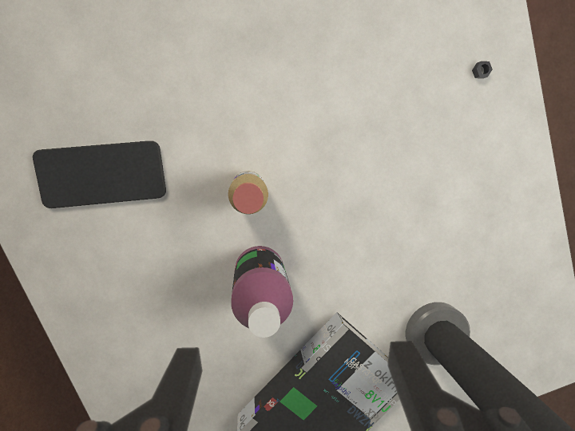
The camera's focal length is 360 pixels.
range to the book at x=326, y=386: 49 centimeters
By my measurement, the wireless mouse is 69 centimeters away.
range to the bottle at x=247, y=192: 35 centimeters
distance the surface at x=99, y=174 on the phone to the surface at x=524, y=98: 56 centimeters
